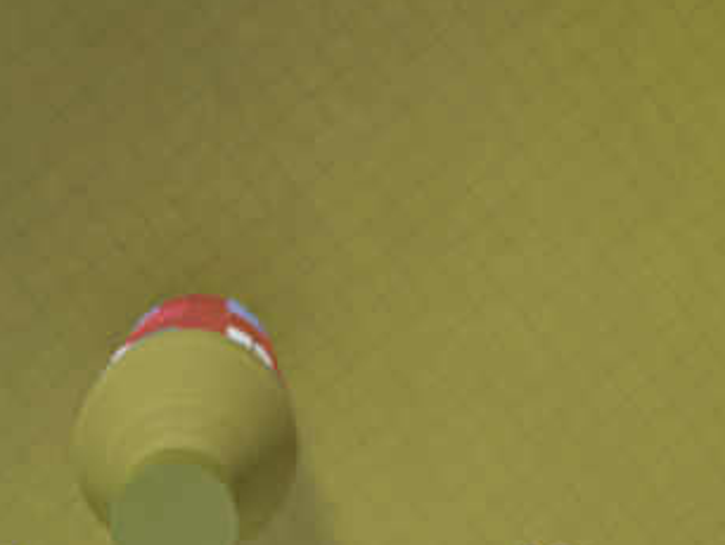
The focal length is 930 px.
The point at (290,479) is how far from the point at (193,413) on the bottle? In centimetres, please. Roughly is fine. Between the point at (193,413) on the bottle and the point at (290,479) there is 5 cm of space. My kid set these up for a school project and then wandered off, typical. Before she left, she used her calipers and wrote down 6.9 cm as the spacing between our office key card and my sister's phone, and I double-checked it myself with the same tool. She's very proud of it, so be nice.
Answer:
5 cm.
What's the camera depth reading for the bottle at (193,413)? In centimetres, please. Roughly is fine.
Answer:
Approximately 26 cm.
